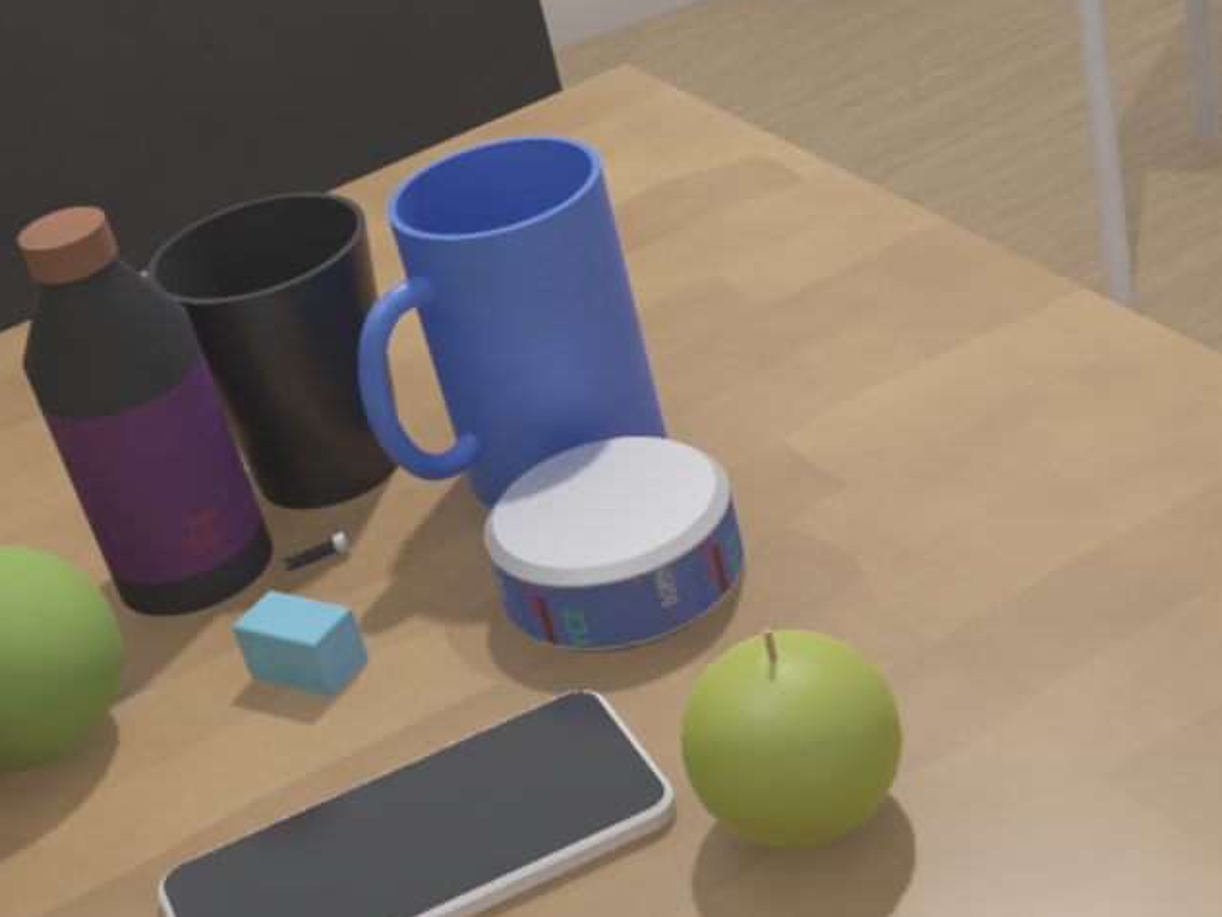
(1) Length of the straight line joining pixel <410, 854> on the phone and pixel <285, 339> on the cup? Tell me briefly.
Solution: approx 22.5 cm
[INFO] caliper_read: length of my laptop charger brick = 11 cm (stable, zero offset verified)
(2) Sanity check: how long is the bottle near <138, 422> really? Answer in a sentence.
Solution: It comes to about 14.9 cm.
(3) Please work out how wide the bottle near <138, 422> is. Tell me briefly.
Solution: 5.8 cm wide.
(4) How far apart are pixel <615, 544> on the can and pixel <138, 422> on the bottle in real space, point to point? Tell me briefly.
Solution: 17.5 cm
